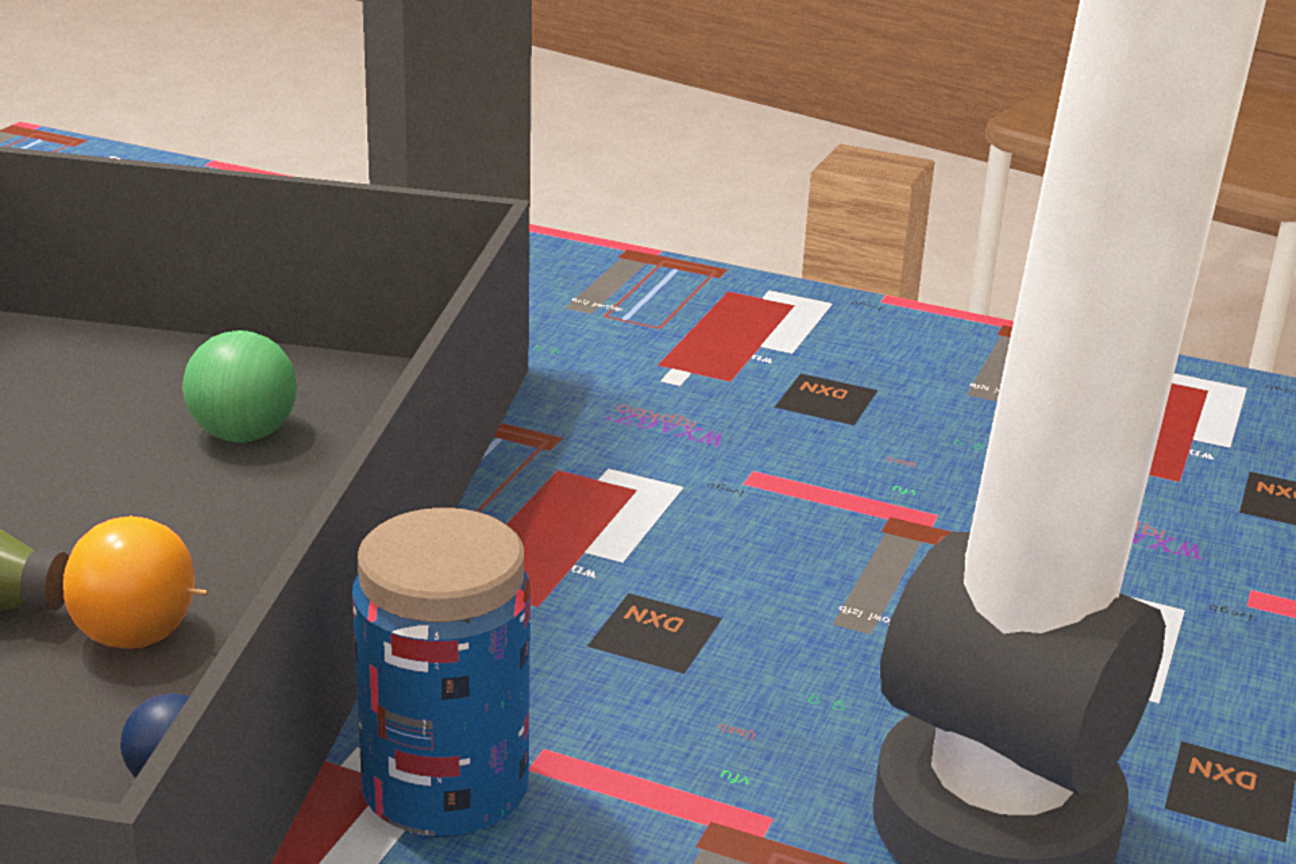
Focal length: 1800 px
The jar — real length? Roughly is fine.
14 cm
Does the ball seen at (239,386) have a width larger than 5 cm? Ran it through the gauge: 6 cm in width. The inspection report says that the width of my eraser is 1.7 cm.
yes
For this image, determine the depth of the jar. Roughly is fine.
69 cm
